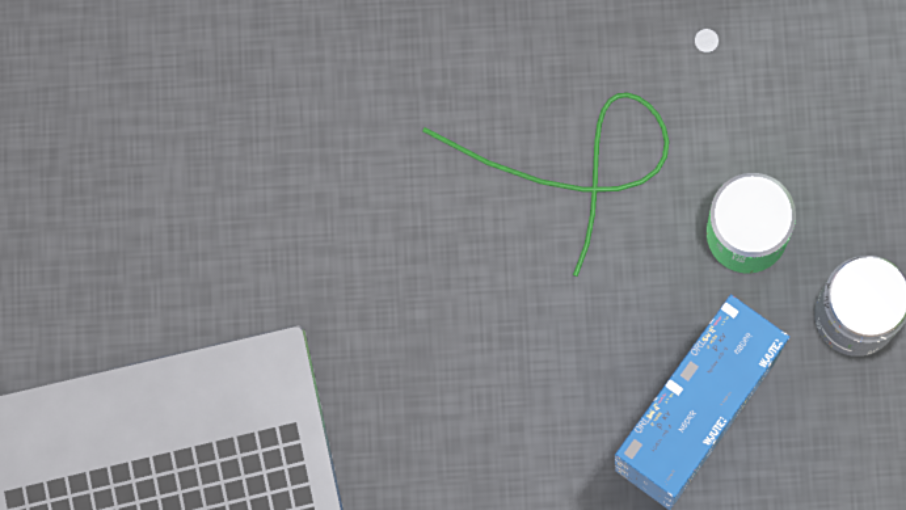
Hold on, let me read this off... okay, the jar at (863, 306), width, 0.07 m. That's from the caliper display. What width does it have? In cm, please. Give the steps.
Actual span ≈ 7.0 cm (as stated)
So the width is 7.0 cm.
